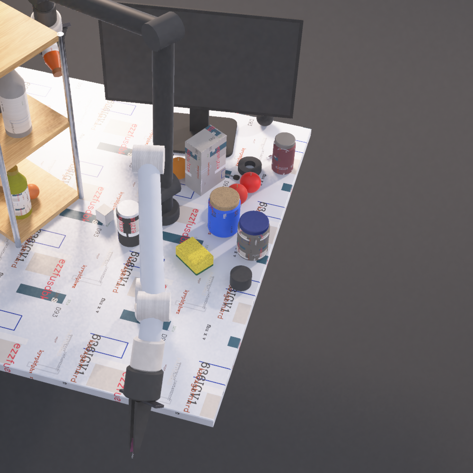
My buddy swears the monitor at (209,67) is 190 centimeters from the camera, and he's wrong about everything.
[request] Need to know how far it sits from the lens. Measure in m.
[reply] approximately 2.53 meters
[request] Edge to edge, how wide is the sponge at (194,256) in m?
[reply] approximately 0.07 meters
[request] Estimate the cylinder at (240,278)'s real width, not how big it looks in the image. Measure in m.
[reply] approximately 0.06 meters
